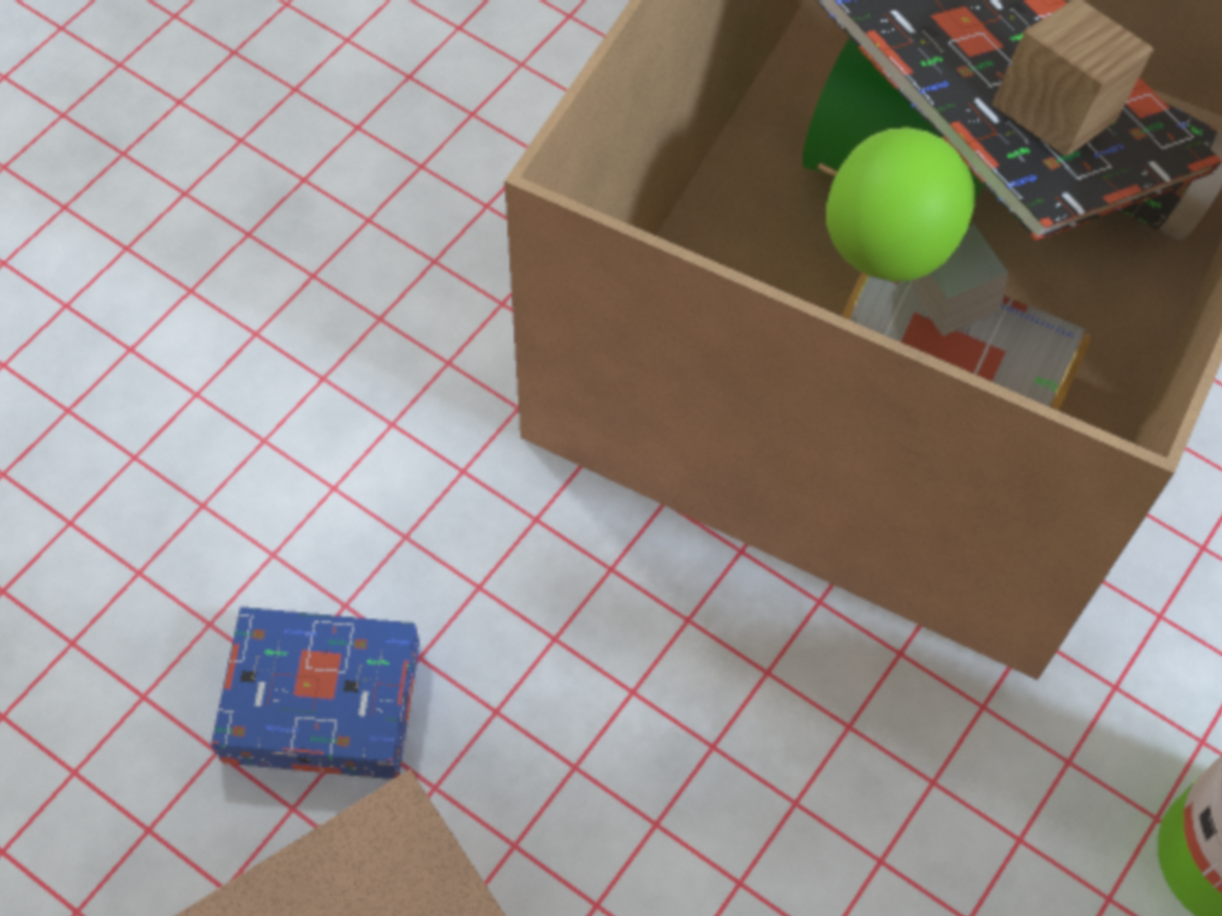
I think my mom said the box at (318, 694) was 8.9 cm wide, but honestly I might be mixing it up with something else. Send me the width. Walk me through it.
Depth: about 81.4 cm
Endpoints: (223, 683), (410, 701)
Span in pixels = sqrt((410 - 223)^2 + (701 - 683)^2) = 188 px
Focal length: about 1680 px
Real span = depth * span in pixels / focal length = 81.4 * 188 / 1680 = 9.1 cm
